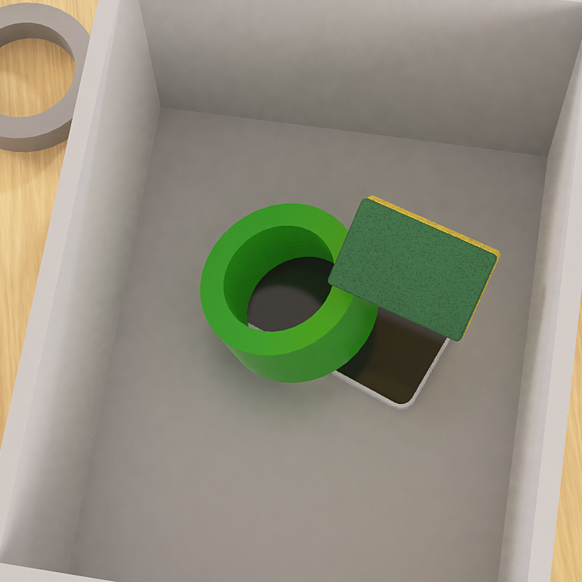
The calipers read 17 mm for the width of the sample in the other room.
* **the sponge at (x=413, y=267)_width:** 61 mm.
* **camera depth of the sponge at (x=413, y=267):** 1056 mm.
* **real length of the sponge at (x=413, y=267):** 90 mm.
